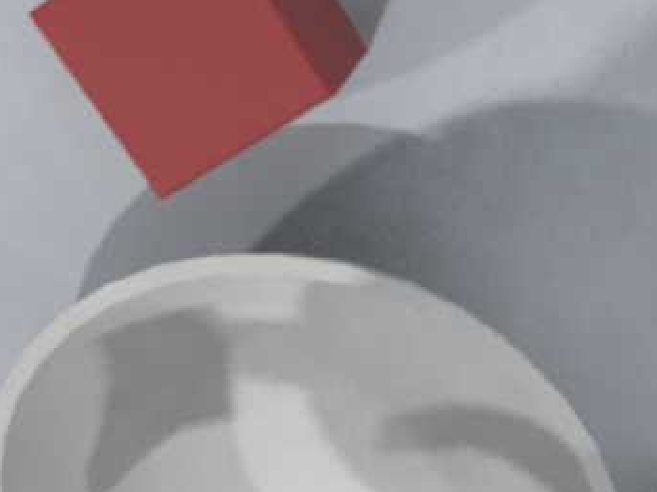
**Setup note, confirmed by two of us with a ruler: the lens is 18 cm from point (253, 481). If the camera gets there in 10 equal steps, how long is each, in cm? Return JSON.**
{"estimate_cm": 1.8}

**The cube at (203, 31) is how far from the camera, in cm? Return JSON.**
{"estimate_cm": 12.1}

